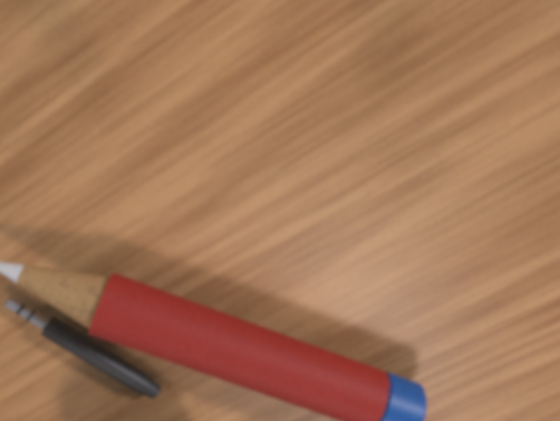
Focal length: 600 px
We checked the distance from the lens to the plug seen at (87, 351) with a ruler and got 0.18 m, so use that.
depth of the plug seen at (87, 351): 0.18 m
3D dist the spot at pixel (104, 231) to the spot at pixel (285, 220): 0.05 m
